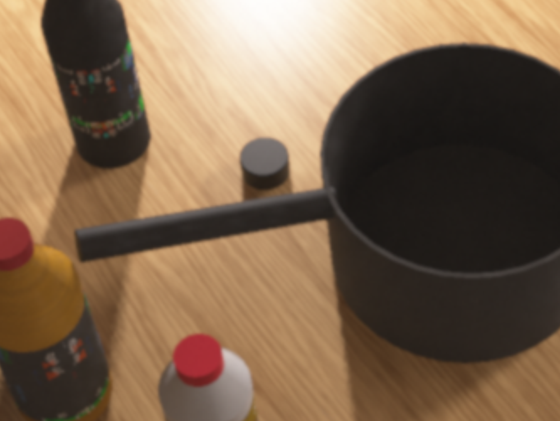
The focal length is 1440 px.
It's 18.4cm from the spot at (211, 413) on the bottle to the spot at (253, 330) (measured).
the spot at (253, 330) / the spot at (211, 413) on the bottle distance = 18.4cm
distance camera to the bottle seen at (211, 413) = 106.7cm
